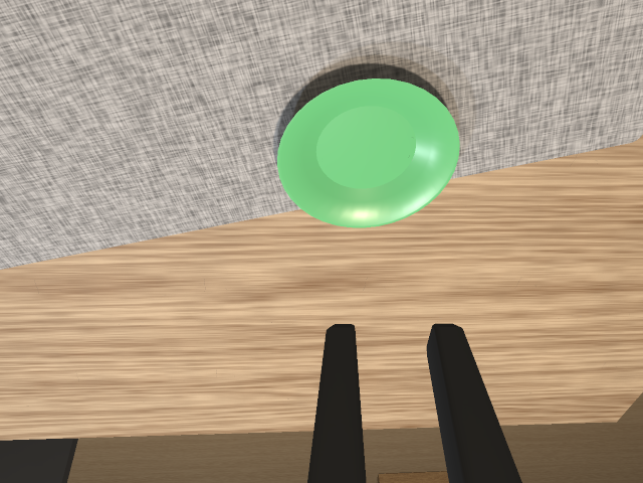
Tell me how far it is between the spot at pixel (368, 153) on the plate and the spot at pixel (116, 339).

15.9 in

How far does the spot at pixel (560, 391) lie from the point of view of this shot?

33.9 in

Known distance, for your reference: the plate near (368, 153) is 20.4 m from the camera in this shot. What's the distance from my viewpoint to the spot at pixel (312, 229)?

23.2 in

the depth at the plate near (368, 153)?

That 20.4 m doesn't fit this picture. I'd estimate 20.4 in.

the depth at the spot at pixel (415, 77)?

18.6 in

